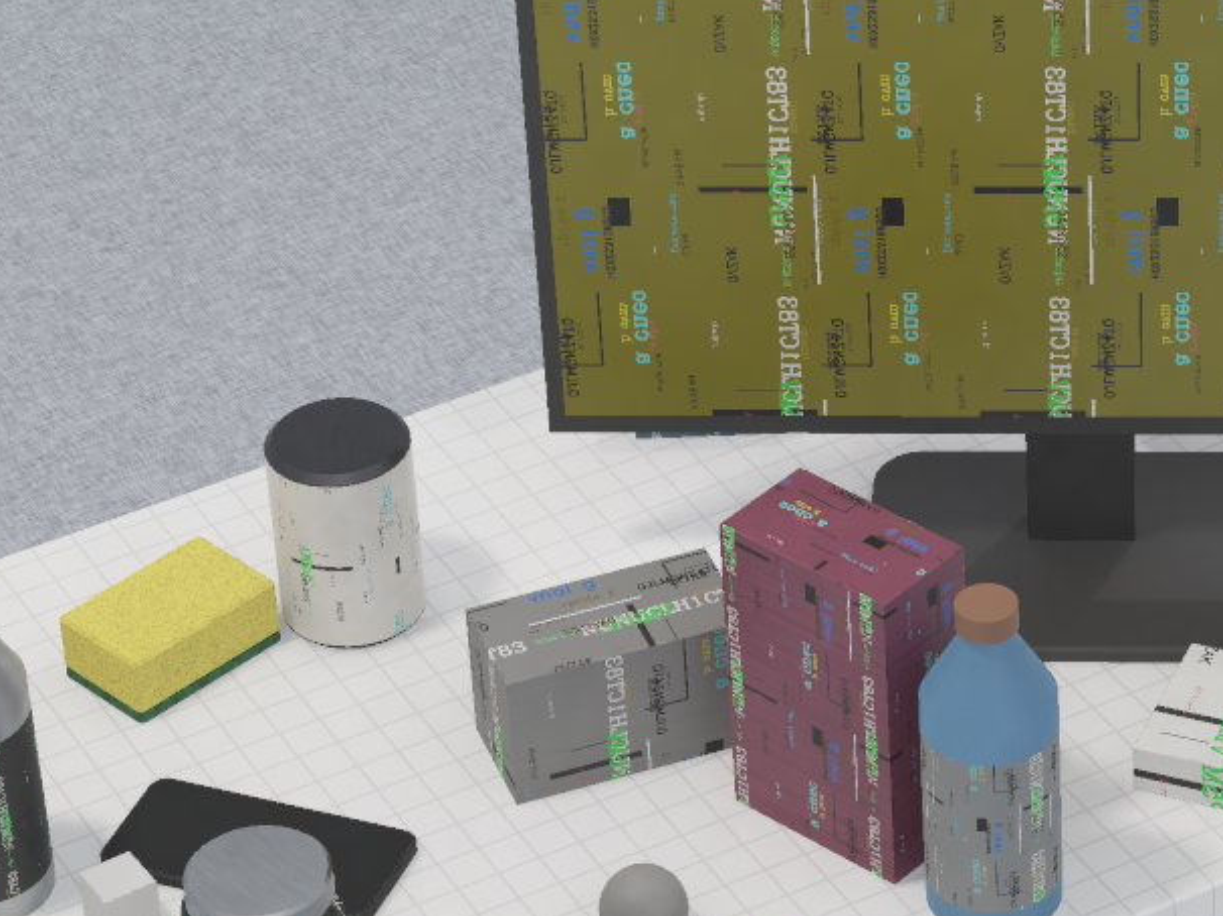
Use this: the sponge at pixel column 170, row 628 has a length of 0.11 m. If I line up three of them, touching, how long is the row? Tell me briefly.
That comes to 0.33 m.
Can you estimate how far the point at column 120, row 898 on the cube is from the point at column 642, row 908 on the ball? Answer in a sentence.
Going straight from the point at column 642, row 908 on the ball to the point at column 120, row 898 on the cube covers 0.26 m.
